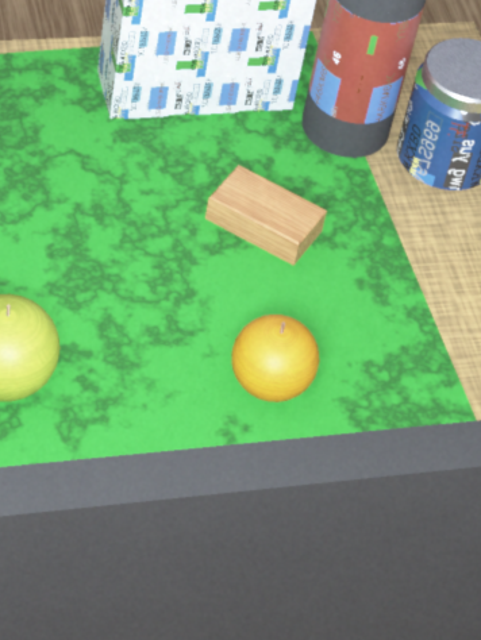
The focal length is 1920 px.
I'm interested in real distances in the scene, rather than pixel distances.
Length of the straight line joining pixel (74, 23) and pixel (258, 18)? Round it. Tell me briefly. Straight-line distance, pixel (74, 23) to pixel (258, 18): 121 cm.
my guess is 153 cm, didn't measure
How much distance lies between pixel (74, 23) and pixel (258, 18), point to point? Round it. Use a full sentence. As the crow flies, pixel (74, 23) to pixel (258, 18) is 121 cm.
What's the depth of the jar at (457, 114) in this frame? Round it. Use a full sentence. The range from the camera to the jar at (457, 114) is 153 cm.
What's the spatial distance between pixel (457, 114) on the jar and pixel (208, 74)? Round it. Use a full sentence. Taking depth into account, pixel (457, 114) on the jar and pixel (208, 74) are 21 cm apart.
